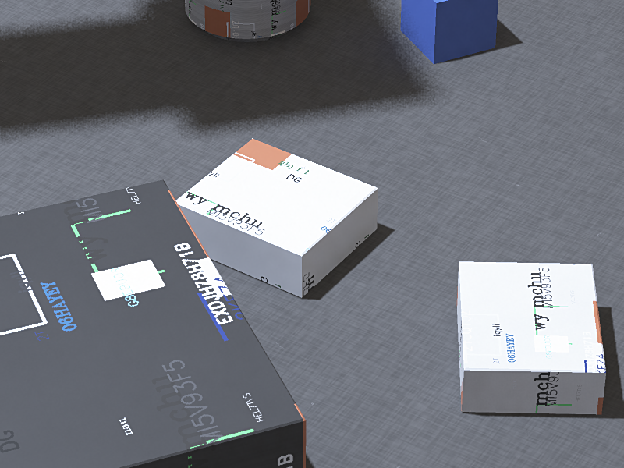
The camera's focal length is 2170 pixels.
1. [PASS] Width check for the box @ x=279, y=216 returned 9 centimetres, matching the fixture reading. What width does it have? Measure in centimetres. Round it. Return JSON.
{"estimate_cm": 9}
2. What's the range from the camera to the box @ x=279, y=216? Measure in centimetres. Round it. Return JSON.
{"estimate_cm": 114}
